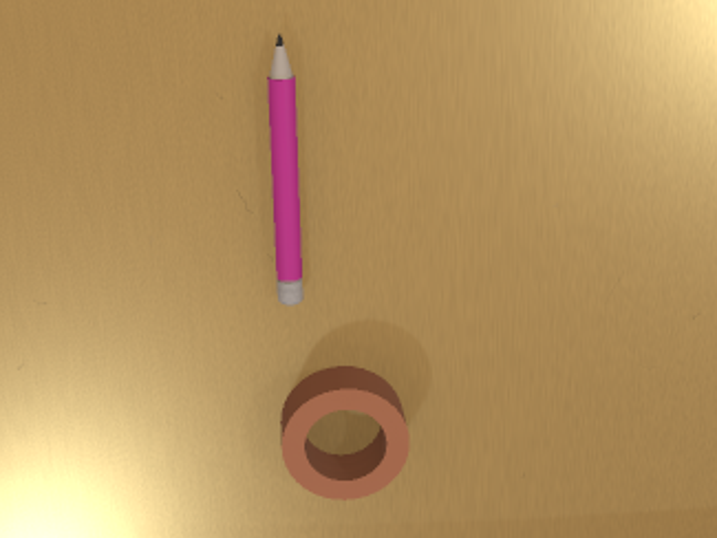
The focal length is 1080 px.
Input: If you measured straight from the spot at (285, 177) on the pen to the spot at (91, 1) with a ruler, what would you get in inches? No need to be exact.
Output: 4in
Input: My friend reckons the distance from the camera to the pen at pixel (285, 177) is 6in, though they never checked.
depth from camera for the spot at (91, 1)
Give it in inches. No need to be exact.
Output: 14in
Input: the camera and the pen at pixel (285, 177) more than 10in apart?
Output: yes
